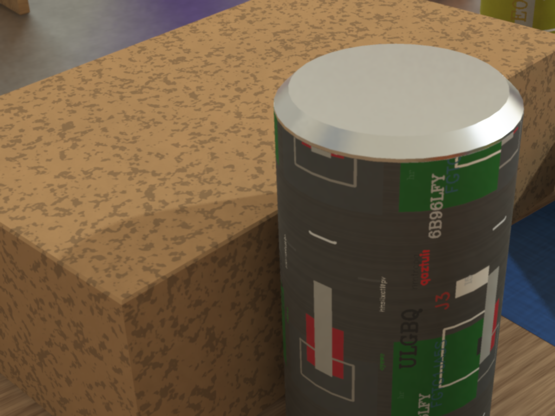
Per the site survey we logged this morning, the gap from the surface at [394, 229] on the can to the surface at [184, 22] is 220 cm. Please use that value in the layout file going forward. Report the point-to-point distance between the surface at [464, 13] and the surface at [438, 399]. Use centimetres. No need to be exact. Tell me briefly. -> 20 cm
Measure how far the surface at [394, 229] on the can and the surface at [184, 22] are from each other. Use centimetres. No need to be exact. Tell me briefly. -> Using the given value, 220 cm.
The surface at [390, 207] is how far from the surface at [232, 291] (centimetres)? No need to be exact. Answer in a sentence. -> It comes to 7 cm.
